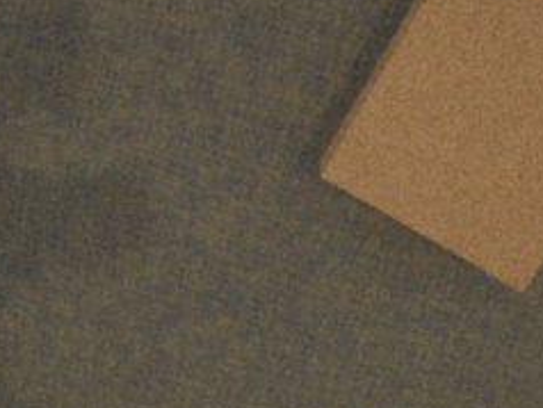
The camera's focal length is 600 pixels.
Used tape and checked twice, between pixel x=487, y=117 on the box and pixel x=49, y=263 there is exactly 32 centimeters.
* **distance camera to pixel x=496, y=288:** 40.8 centimeters
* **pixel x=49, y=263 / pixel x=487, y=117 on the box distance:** 32 centimeters
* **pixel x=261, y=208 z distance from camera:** 40.3 centimeters
